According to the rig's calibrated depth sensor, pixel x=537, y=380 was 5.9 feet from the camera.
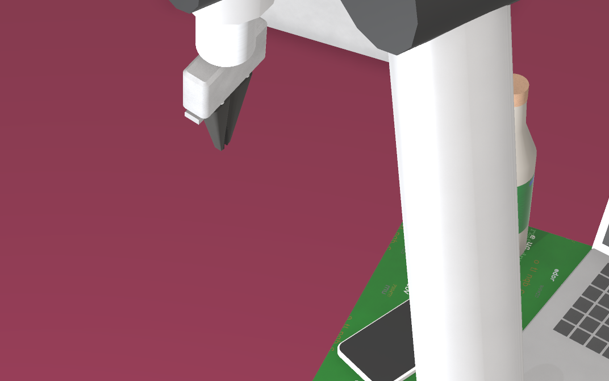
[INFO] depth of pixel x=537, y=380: 5.9 feet
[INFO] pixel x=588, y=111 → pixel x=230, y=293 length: 2.2 feet
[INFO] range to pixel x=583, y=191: 9.3 feet
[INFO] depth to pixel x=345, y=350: 6 feet
